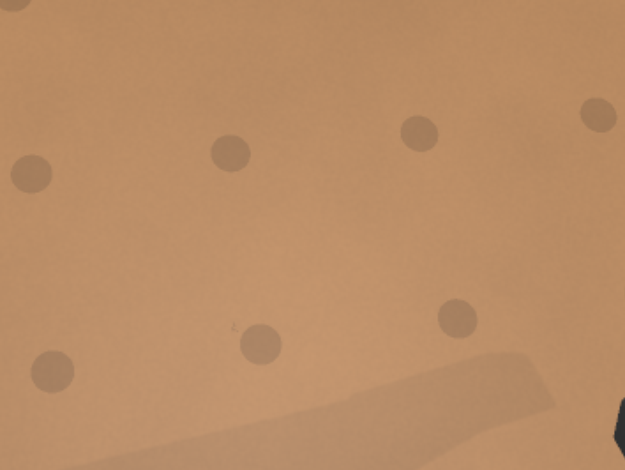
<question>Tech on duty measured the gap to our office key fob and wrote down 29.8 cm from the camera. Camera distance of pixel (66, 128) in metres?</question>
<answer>0.152</answer>
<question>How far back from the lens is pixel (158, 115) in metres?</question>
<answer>0.155</answer>
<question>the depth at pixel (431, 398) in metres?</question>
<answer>0.149</answer>
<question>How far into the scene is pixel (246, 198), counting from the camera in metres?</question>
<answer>0.153</answer>
